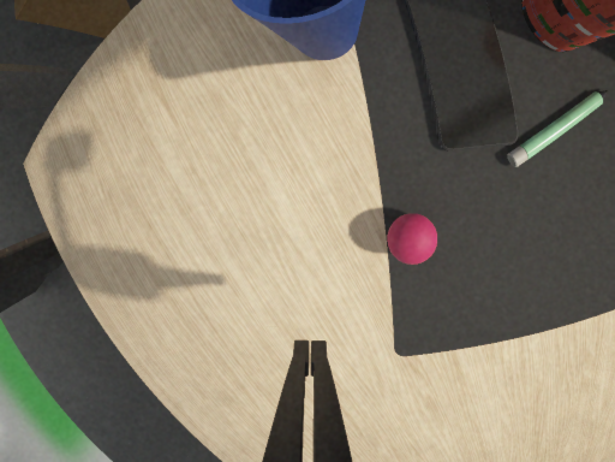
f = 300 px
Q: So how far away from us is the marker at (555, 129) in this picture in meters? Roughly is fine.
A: 0.18 m
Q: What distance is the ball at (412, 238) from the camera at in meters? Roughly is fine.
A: 0.2 m
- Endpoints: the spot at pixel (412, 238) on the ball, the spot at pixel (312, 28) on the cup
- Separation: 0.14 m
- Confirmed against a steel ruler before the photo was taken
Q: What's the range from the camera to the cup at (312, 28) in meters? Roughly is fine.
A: 0.11 m
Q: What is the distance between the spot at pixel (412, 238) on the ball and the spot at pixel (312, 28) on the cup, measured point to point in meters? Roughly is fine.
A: 0.14 m
